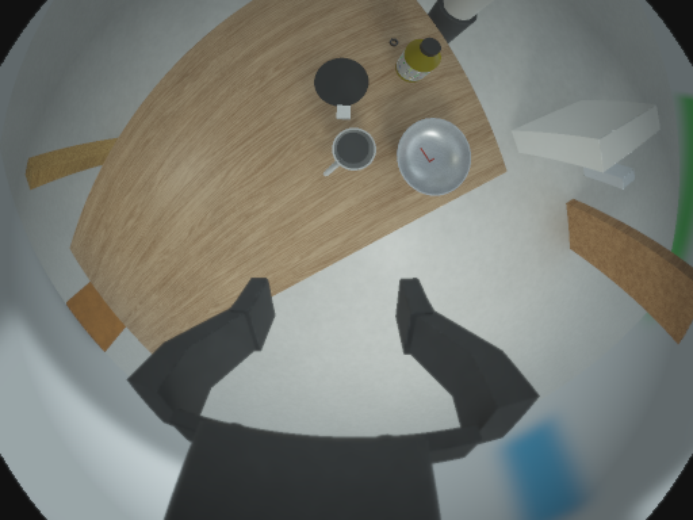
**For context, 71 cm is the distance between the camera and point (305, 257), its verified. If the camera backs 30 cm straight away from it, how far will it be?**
That comes to 101 cm.

